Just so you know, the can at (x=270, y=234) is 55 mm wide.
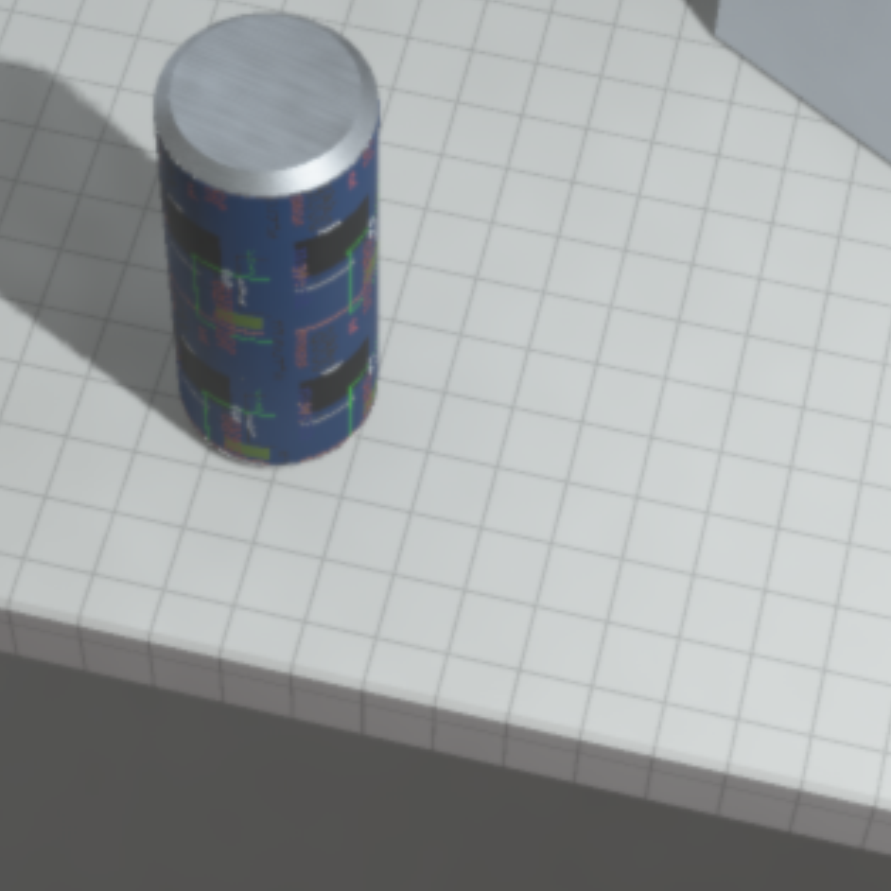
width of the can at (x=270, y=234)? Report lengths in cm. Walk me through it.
Physical span = 5.5 cm (from the question)
No estimate is needed, so the answer is 5.5 cm.
